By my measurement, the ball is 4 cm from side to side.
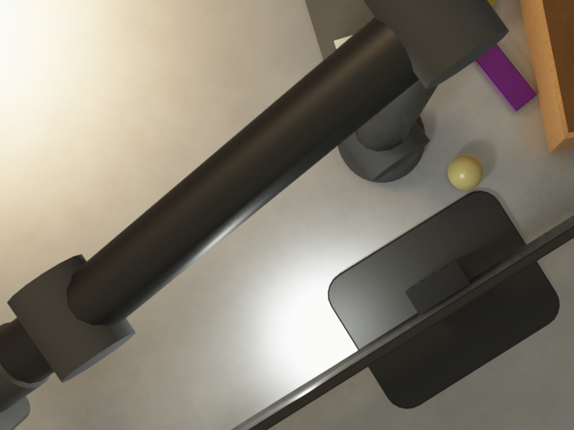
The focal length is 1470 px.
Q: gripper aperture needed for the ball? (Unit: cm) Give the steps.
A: Physical size = 4.0 cm (as stated)
So the width is 4.0 cm.
